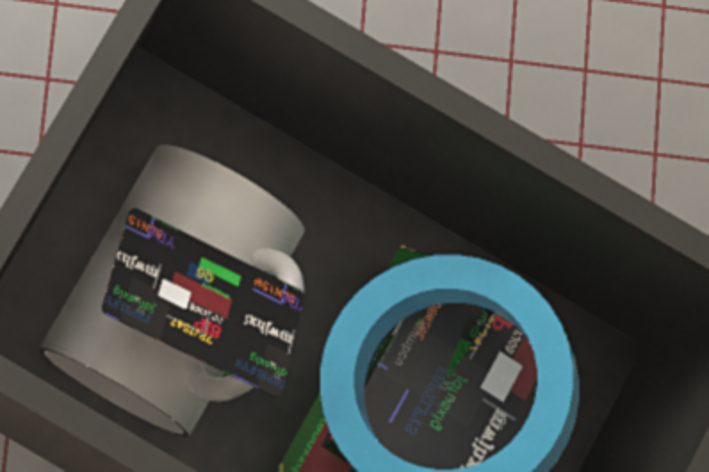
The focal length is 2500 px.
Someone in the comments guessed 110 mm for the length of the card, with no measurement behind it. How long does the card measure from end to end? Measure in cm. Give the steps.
Depth ≈ 104.5 cm
Opposite edges: (116, 259), (292, 344)
Apparent span = √((292 - 116)² + (344 - 259)²) = 195 px
Actual span = depth × apparent span / focal length = 104.5 × 195 / 2500 = 8.2 cm
